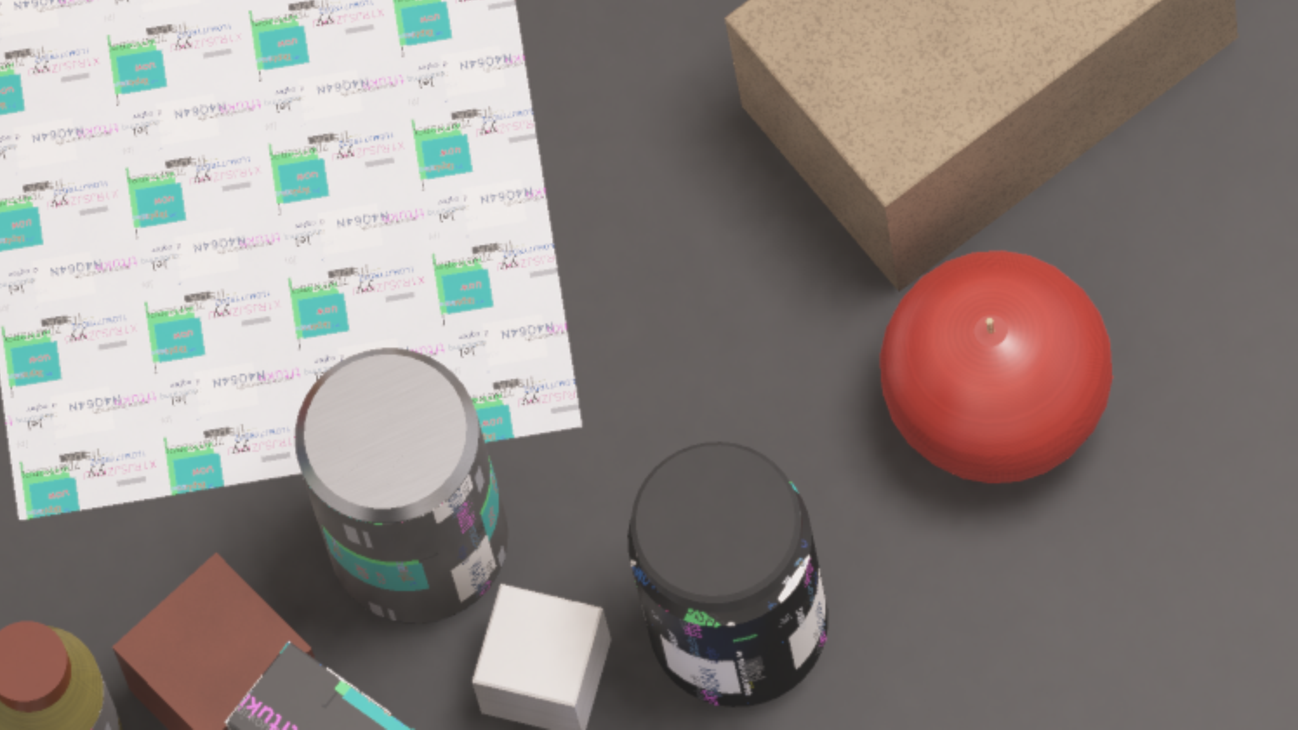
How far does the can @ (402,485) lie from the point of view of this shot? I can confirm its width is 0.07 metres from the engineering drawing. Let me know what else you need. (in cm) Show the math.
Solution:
Actual size ≈ 7.0 cm (your figure)
Opposite edges: (315, 514), (488, 456)
Size in the image = √((488 − 315)² + (514 − 456)²) = 182 px
Focal length ≈ 10390 px
Distance = focal length × actual size ÷ size in the image = 10390 × 7.0 ÷ 182 = 399.6 cm
